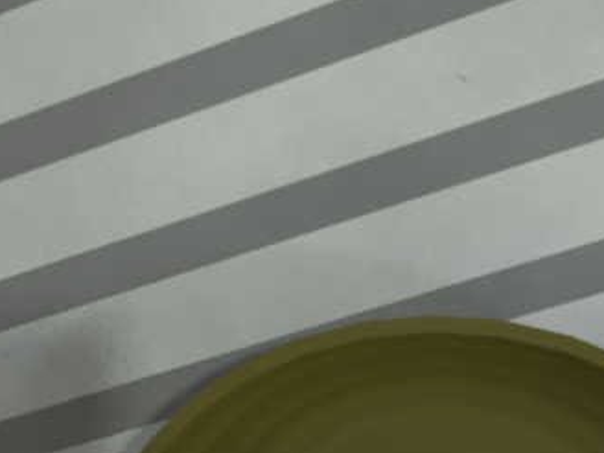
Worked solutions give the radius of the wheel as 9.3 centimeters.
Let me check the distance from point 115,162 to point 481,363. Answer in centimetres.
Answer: In the real scene, point 115,162 and point 481,363 are separated by 8 centimeters, point to point.
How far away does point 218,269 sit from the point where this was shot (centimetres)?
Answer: The depth of point 218,269 is 17.6 centimeters.
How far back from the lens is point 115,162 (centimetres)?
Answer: The camera sees point 115,162 at a depth of 17.3 centimeters.
